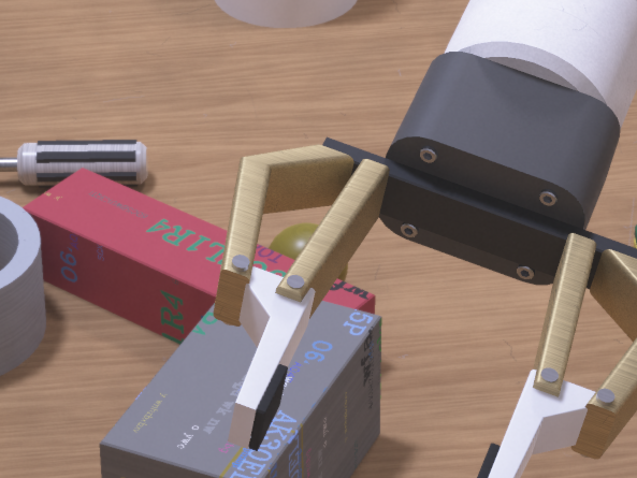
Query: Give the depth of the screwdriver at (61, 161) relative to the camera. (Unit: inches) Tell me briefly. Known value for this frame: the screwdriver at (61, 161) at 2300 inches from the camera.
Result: It looks closer to 53.4 inches, so I'd double-check that 2300 inches.
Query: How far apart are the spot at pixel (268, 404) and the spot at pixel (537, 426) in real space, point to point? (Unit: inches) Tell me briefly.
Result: The distance is about 2.7 inches.
